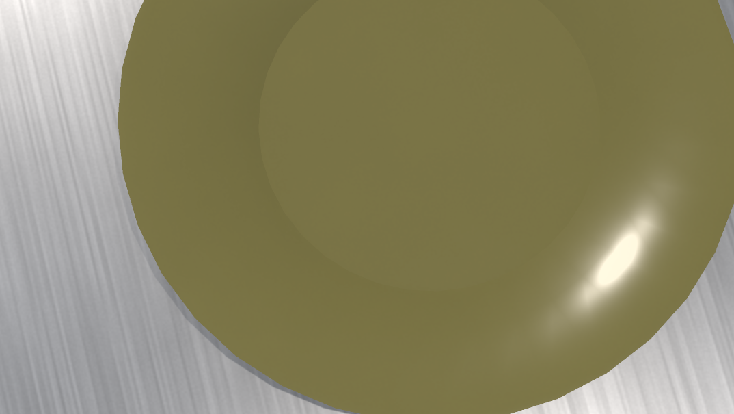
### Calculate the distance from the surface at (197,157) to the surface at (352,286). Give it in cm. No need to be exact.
Roughly 5 cm in a straight line.

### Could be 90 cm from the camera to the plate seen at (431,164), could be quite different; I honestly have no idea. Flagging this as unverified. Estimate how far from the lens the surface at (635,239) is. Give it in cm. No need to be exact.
It's roughly 42 cm from the lens.

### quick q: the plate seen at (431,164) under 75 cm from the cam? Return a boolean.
true

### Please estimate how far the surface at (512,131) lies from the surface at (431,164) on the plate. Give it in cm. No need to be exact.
Somewhere around 2 cm.

